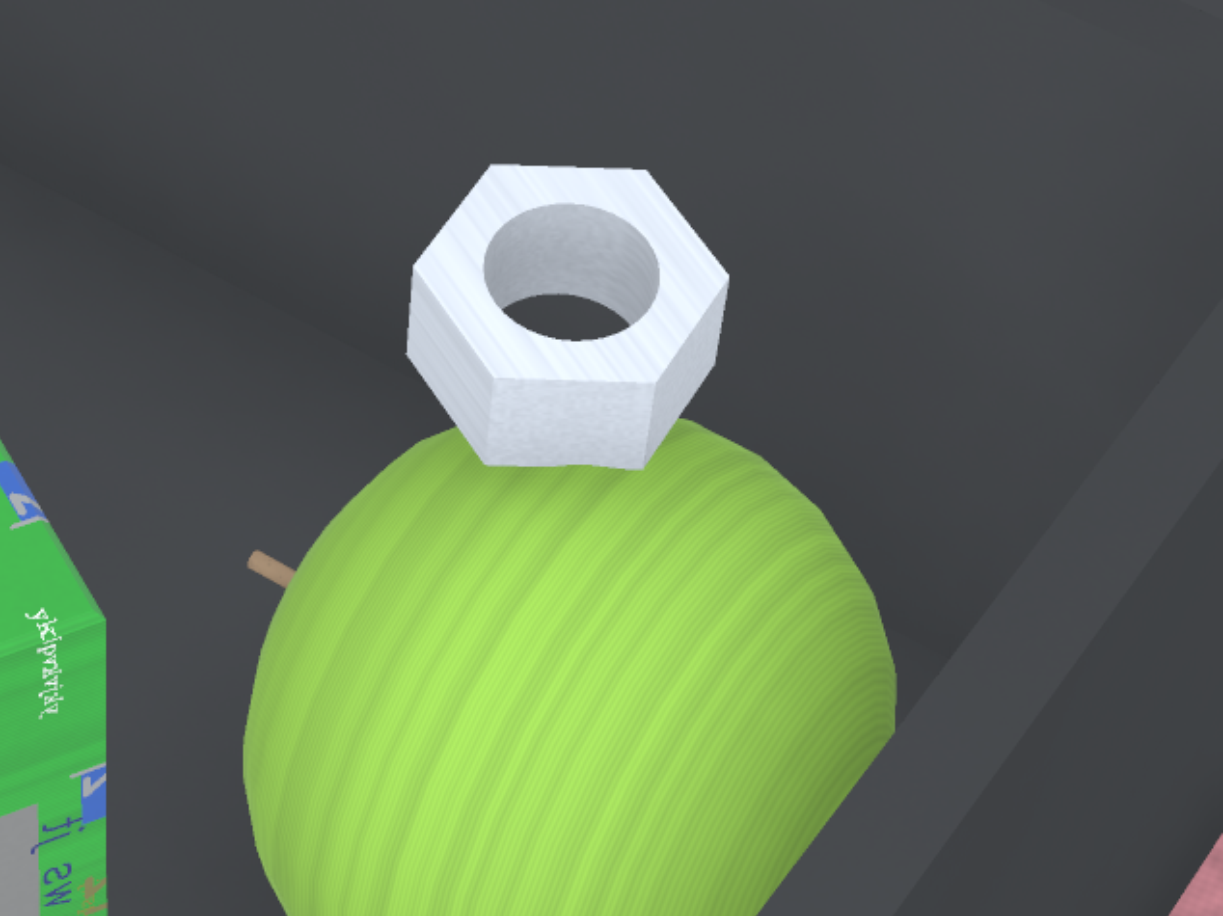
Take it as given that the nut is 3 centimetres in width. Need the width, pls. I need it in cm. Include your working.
Real size = 3.0 cm (from the question)
No estimate is needed, so the answer is 3.0 cm.
